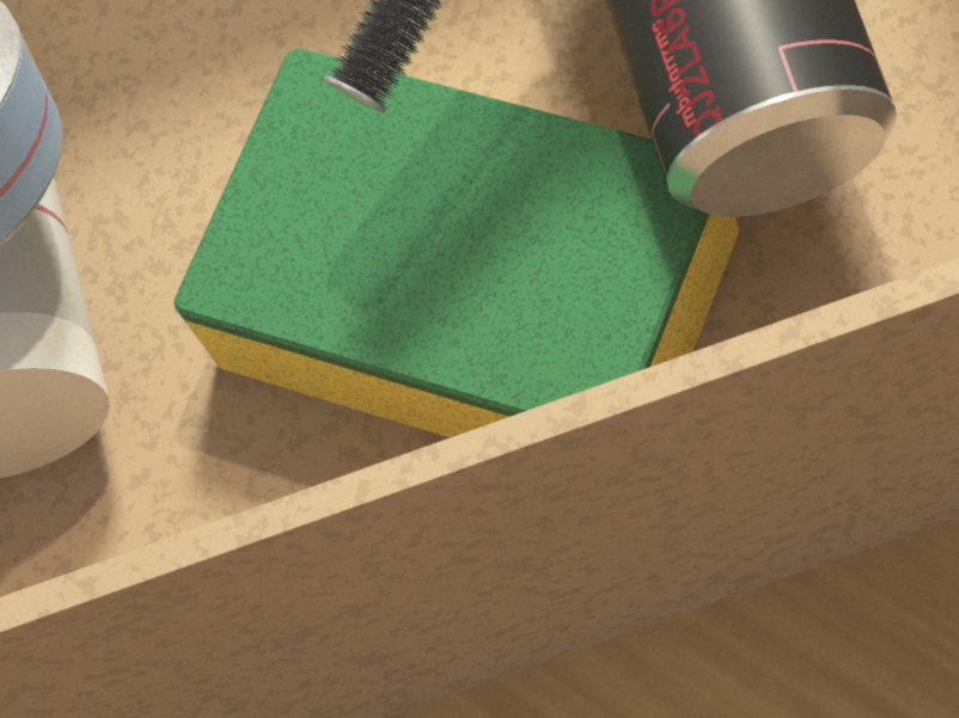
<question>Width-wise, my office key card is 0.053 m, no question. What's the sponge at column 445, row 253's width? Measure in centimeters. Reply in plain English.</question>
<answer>It measures about 8 cm.</answer>
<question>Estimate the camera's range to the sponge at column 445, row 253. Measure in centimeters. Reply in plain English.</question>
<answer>62.8 cm from the camera.</answer>
